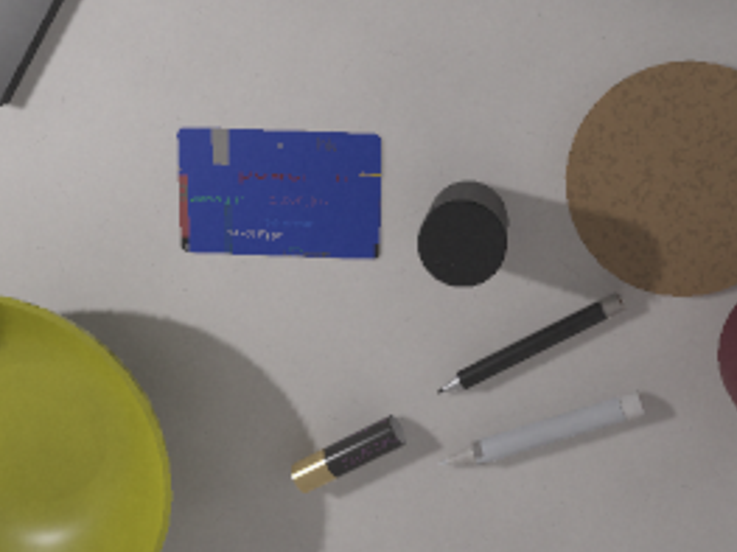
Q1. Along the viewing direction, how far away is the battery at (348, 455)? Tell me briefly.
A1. 401 mm or so.

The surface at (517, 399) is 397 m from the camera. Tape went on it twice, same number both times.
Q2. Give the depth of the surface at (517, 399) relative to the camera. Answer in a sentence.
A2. 397 m can't be right. It looks like about 397 mm.

